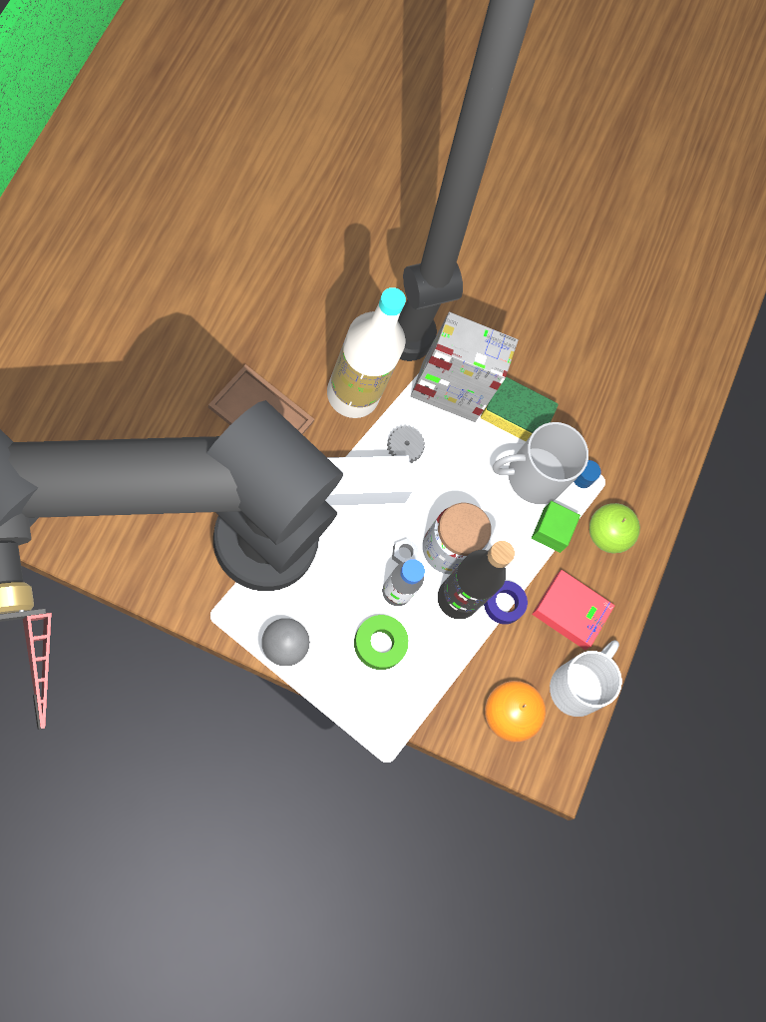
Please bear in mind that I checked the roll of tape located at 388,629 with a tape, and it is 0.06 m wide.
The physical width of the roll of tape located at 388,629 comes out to 0.06 m.
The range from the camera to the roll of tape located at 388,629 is 1.49 m.
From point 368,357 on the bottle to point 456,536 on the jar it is 0.21 m.
